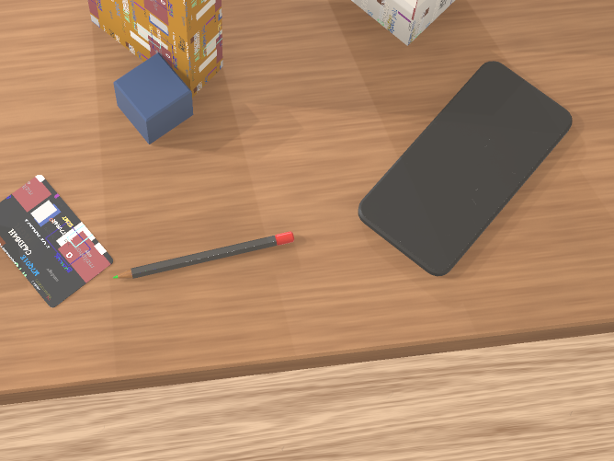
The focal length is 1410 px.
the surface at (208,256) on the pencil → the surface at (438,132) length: 18.7 centimetres.
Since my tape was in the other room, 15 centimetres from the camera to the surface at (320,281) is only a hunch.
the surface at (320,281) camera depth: 96.5 centimetres.
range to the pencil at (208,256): 96 centimetres.
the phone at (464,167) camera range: 99.2 centimetres.
